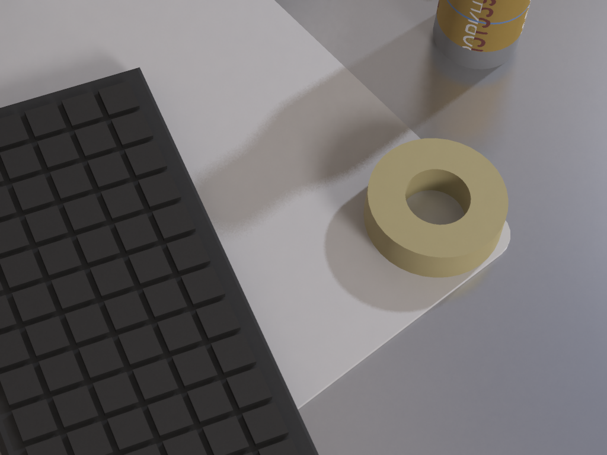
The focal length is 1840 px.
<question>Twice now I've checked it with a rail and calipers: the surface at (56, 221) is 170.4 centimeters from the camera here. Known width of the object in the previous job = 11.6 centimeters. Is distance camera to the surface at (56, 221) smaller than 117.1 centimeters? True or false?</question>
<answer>false</answer>
